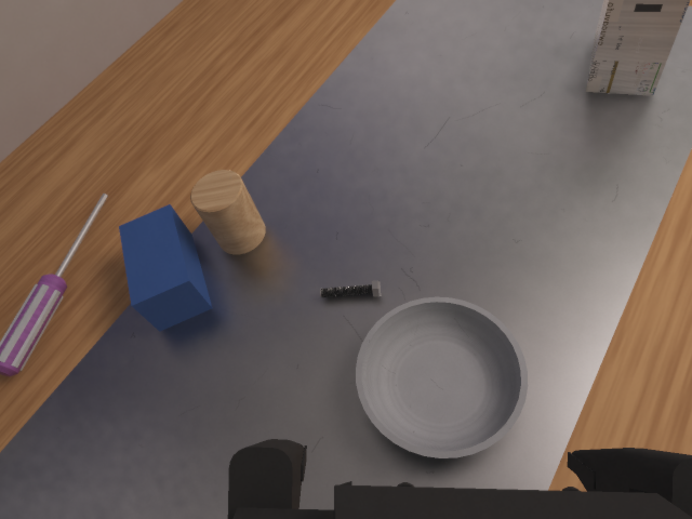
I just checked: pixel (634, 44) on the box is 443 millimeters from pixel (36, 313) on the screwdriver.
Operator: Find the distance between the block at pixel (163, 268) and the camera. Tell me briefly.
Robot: The camera is 318 millimeters from the block at pixel (163, 268).
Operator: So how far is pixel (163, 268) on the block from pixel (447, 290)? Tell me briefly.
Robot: Straight line: 178 millimeters.
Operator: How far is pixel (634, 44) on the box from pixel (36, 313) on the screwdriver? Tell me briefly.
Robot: According to the information above, 443 millimeters.
